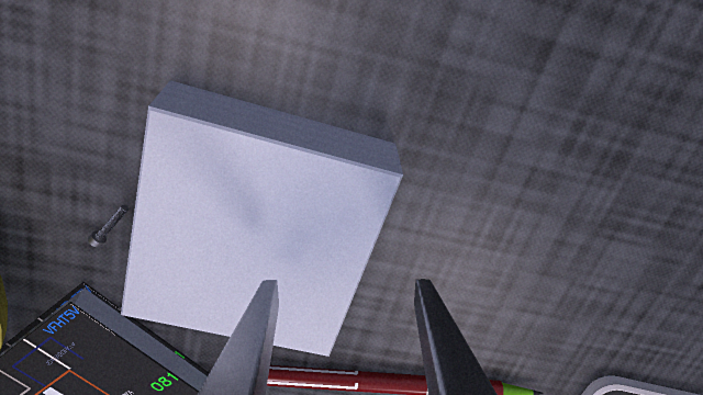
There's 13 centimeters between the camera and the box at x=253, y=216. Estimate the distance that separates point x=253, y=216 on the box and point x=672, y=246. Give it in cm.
It comes to 12.7 centimeters.
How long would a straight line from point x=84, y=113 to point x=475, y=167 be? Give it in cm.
10.4 centimeters
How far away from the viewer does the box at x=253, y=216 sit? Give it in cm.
13 centimeters from the camera.
